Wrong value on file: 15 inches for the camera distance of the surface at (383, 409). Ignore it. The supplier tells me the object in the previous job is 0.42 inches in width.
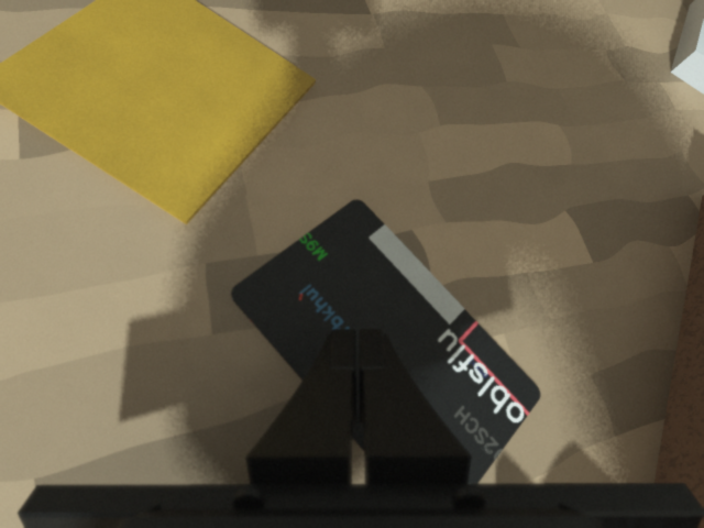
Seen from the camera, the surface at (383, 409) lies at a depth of 4 inches.
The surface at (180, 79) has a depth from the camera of 6 inches.
